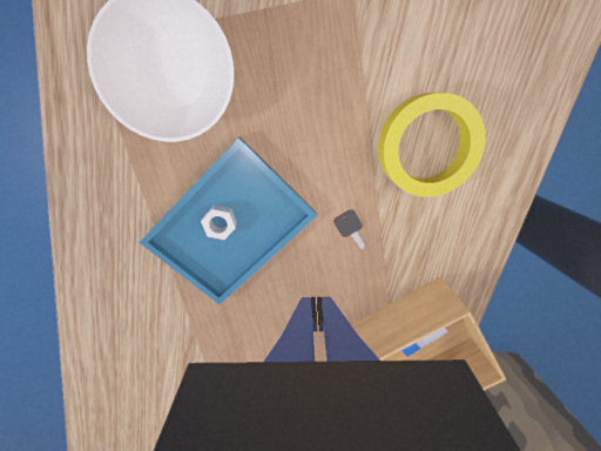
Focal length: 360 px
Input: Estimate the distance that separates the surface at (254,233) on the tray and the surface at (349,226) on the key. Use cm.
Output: 11.1
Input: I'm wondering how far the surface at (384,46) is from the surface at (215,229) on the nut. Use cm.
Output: 25.9
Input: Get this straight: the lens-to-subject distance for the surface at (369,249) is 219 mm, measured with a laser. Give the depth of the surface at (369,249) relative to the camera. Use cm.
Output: 21.9
